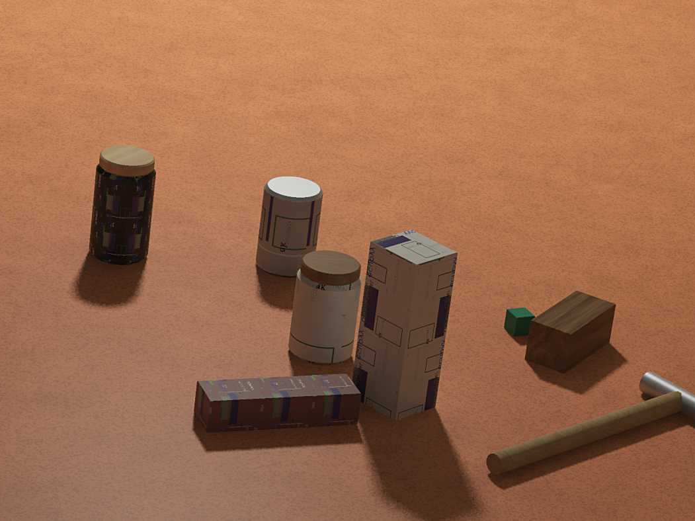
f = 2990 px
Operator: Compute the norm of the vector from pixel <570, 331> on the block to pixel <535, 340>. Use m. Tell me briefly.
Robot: roughly 0.05 metres
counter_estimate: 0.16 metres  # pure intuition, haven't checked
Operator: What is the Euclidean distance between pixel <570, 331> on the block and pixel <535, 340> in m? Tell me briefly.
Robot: Estimated: 0.05 metres.
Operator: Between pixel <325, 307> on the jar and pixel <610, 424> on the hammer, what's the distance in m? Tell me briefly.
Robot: I'd say 0.36 metres.
